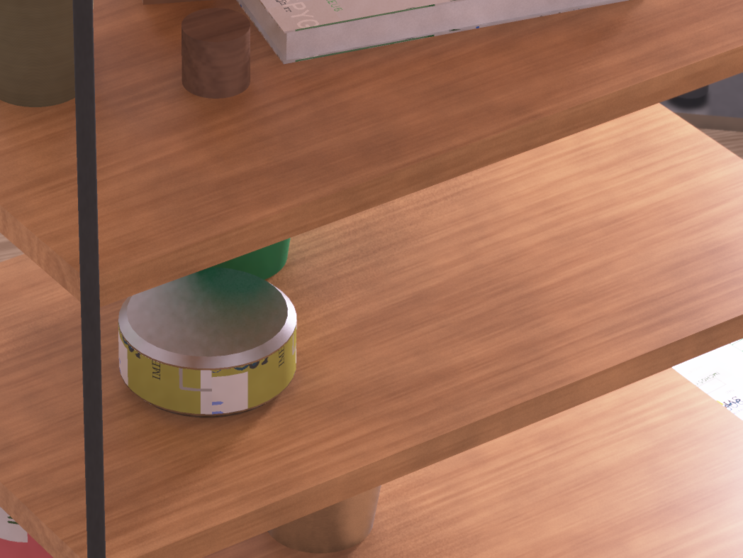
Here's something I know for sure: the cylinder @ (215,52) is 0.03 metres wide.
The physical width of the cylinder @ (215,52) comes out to 0.03 metres.
